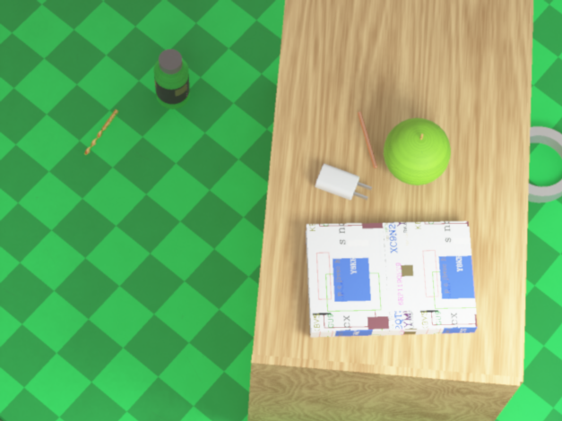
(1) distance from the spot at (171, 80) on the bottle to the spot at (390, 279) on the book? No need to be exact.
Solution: 0.5 m
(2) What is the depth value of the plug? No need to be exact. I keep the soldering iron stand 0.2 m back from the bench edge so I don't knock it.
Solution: 1.6 m
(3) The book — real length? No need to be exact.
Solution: 0.2 m
